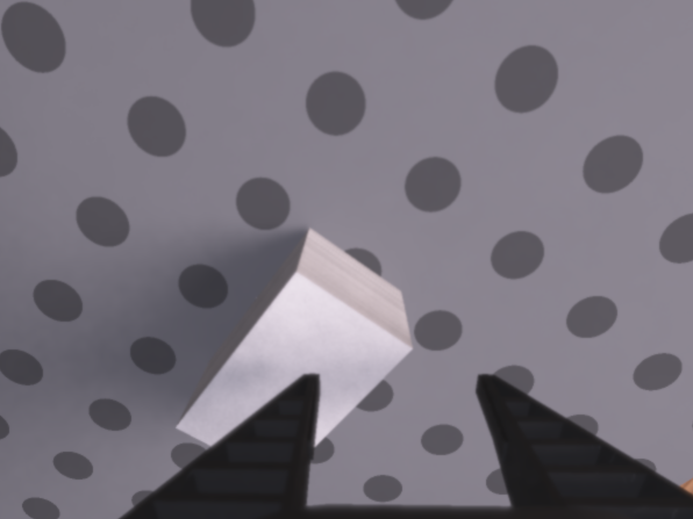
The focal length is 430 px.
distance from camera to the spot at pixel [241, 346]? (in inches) 4.5 inches
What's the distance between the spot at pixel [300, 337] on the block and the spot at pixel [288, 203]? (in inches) 1.7 inches
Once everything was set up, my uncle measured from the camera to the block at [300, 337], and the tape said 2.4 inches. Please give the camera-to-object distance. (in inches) 2.4 inches
